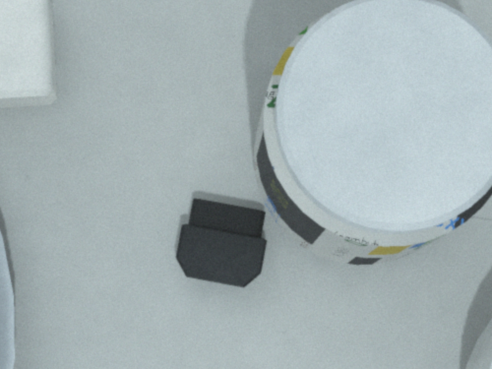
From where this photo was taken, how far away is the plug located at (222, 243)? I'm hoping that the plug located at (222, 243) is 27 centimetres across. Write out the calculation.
True size ~ 3.1 cm
Opposite edges: (180, 235), (263, 251)
Size in the image = sqrt((263 - 180)**2 + (251 - 235)**2) = 85 px
Focal length ~ 1560 px
Depth = focal length * true size / size in the image = 1560 * 3.1 / 85 = 56.9 cm
